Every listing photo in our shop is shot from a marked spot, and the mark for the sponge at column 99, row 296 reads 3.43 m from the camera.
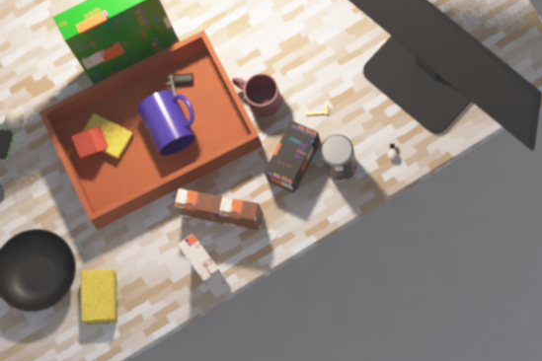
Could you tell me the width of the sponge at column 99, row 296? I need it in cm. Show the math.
Distance from the camera = 343.0 cm (as stated)
Edges: (81, 296), (116, 296)
Apparent size = 116 − 81 = 35 px
Focal length ≈ 1710 px
Real size = distance from the camera × apparent size / focal length = 343.0 × 35 / 1710 = 7.0 cm
